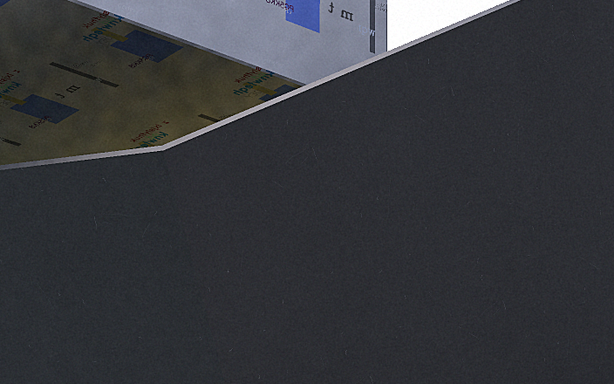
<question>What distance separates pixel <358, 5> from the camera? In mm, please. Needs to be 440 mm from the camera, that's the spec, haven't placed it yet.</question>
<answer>Around 914 mm.</answer>
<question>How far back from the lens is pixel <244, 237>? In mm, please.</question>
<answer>Around 725 mm.</answer>
